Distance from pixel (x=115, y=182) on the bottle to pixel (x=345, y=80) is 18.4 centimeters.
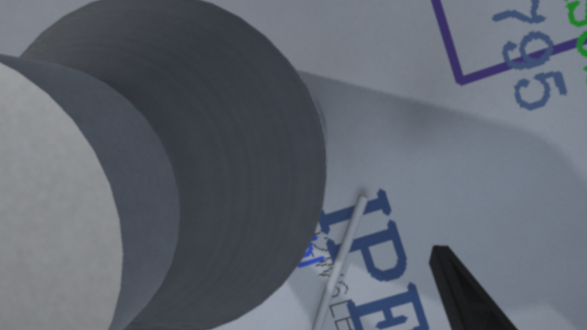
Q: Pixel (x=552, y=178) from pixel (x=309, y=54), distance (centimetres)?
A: It comes to 12.9 centimeters.
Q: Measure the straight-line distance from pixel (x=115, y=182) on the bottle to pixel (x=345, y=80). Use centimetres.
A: It's 18.4 centimeters.
